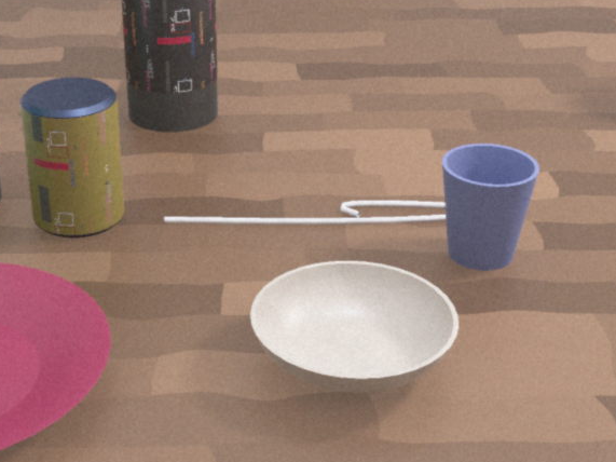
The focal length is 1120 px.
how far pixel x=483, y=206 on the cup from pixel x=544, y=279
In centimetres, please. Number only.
7.7
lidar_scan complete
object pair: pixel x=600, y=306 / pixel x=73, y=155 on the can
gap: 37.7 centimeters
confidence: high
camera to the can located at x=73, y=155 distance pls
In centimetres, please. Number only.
78.4
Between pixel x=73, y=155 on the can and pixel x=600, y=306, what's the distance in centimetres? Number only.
37.7
